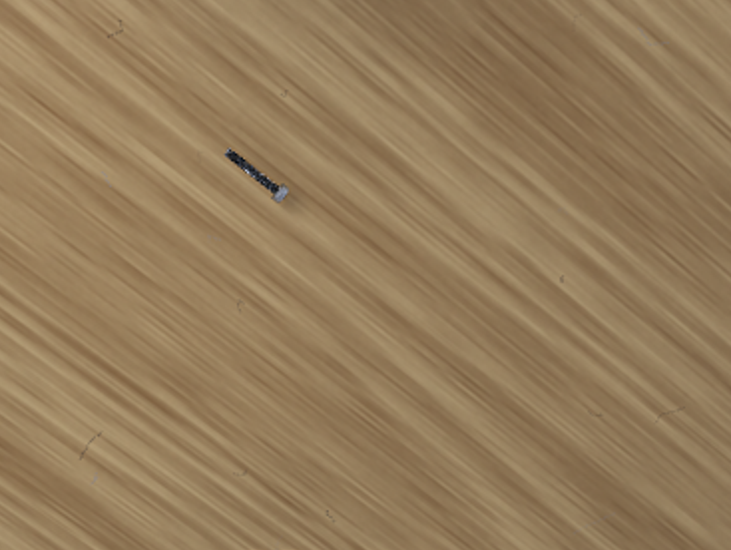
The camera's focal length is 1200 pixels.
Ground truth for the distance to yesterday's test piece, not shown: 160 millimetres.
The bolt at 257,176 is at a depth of 347 millimetres.
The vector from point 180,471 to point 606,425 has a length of 136 millimetres.
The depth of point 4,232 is 349 millimetres.
